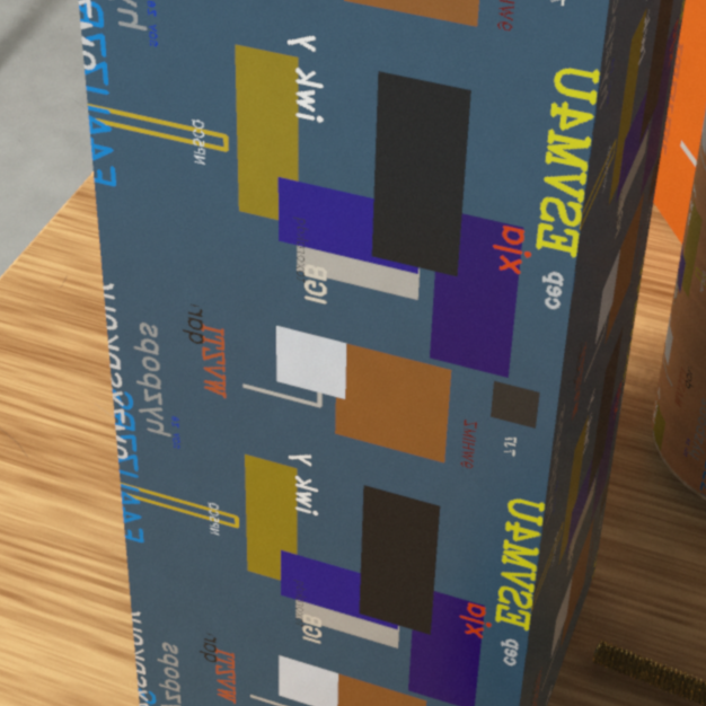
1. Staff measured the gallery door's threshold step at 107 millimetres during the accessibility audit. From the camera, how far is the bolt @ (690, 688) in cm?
Approximately 35.1 centimeters
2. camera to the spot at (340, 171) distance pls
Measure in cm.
Approximately 25.1 centimeters
